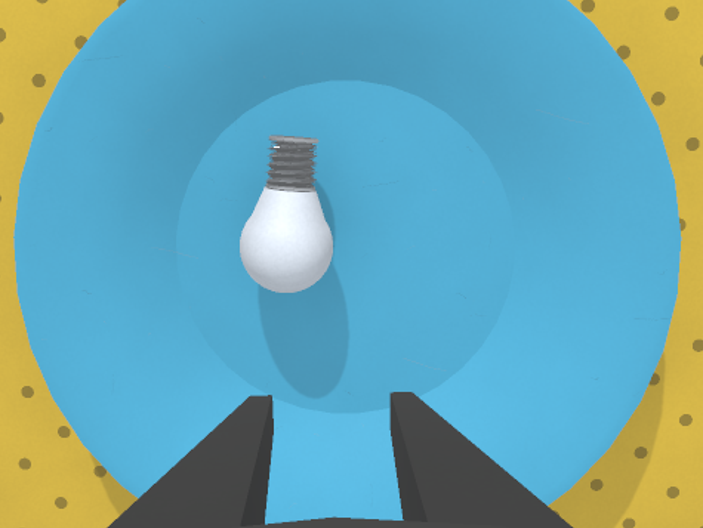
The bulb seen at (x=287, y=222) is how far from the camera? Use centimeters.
That's 15.9cm.
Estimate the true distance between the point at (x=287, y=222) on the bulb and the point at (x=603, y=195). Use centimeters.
Around 7.3cm, point to point.
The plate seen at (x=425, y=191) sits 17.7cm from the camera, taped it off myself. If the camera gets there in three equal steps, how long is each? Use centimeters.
Going by the figure you gave, it's 5.9cm.
